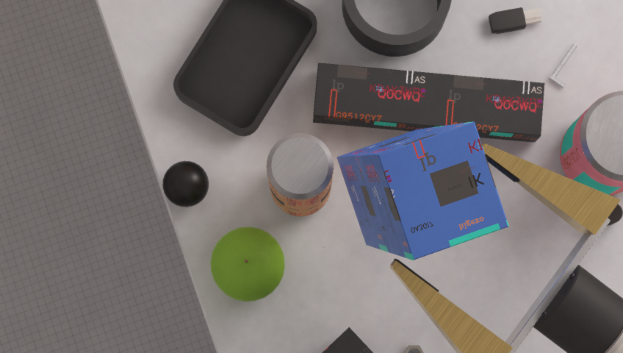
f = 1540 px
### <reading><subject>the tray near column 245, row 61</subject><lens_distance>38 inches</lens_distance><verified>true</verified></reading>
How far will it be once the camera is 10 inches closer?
28 inches

